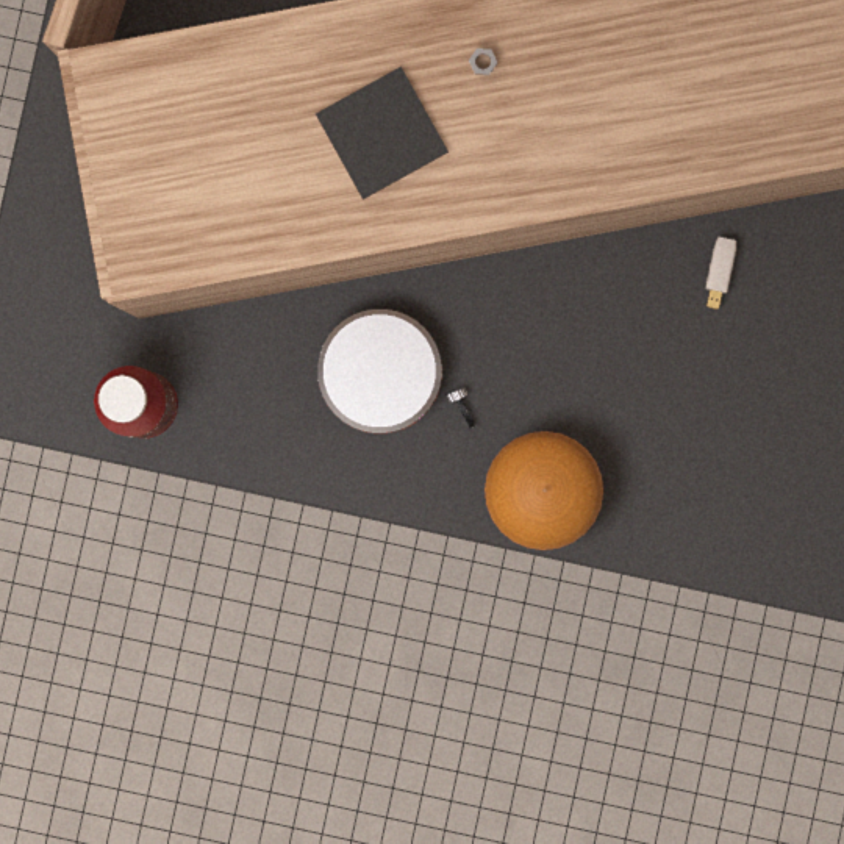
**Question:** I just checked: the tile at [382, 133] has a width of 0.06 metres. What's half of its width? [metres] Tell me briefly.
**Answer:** That comes to 0.03 metres.

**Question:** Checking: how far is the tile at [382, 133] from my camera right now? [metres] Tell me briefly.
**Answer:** The camera is 2.26 metres from the tile at [382, 133].

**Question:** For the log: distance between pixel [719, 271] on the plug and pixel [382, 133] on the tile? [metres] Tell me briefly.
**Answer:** 0.3 metres

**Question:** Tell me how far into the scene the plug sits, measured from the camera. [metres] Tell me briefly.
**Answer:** The camera is 2.45 metres from the plug.

